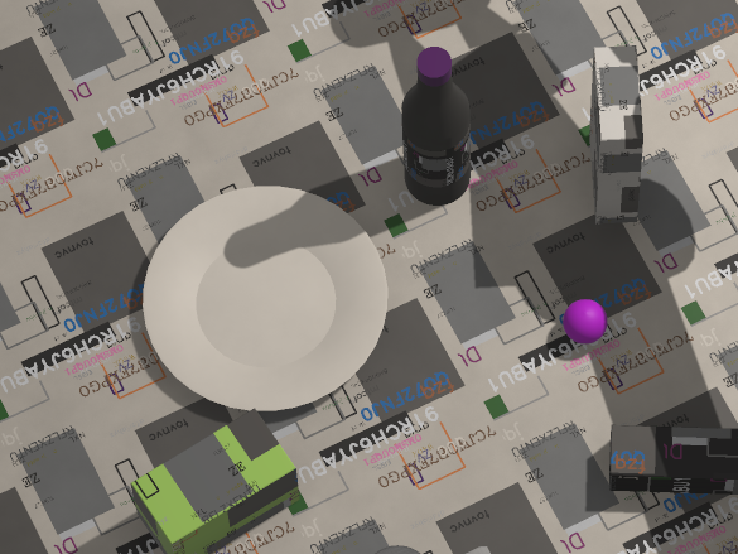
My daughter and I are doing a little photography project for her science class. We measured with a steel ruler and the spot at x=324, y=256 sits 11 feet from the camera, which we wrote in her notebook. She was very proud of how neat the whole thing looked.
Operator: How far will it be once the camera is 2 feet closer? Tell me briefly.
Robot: It works out to 9 feet.
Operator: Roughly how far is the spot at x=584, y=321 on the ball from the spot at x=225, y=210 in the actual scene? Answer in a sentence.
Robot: The 3D distance between the spot at x=584, y=321 on the ball and the spot at x=225, y=210 comes to 1 foot.
